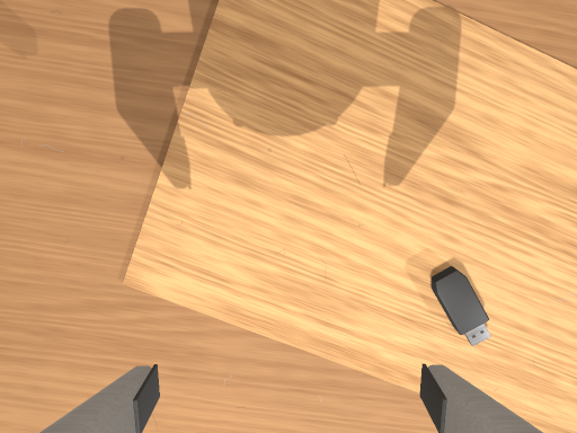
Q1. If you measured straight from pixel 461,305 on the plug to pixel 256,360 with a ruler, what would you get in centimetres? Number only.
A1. 12.4

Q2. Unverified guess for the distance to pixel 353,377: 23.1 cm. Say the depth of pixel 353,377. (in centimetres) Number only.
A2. 23.5

